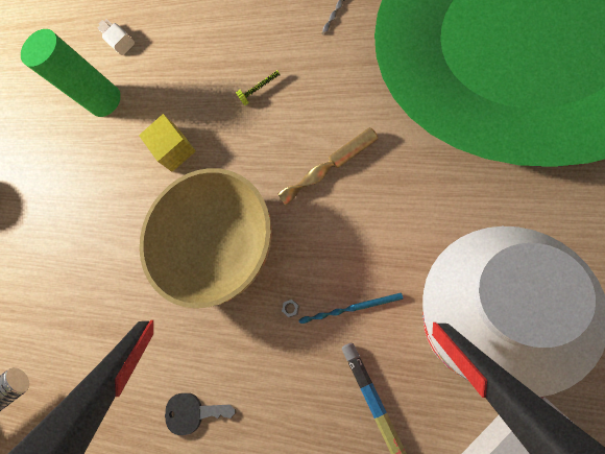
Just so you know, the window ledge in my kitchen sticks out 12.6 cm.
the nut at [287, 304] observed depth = 29.2 cm
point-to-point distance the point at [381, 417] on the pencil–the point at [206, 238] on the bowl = 15.7 cm
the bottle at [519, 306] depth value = 13.8 cm
